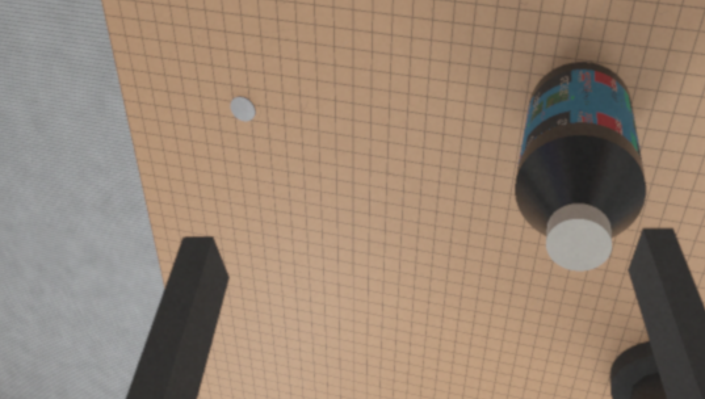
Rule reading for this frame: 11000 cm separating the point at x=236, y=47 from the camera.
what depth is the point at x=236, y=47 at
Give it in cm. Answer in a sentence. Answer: I think there's been a mix-up: it looks like 46 cm, not 11000 cm.
